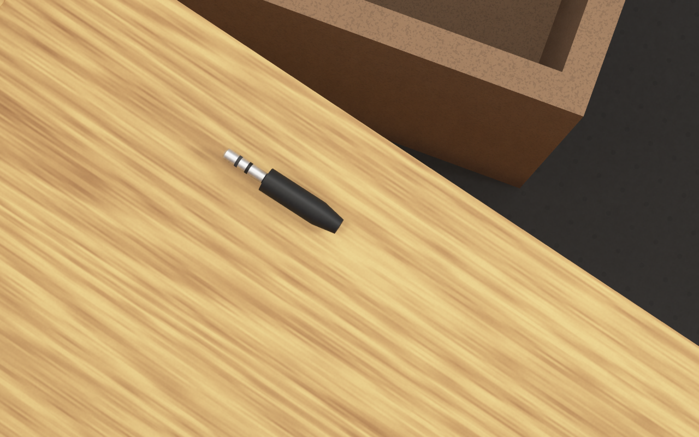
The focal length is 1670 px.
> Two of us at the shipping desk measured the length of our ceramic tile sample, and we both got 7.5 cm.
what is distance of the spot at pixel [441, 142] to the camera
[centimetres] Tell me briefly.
Estimated at 73.3 cm.
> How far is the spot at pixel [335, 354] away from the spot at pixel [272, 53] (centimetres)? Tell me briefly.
Close to 21.9 cm.
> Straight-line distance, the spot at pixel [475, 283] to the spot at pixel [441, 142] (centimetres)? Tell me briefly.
About 26.1 cm.
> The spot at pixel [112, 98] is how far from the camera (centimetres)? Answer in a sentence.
That's 48.2 cm.
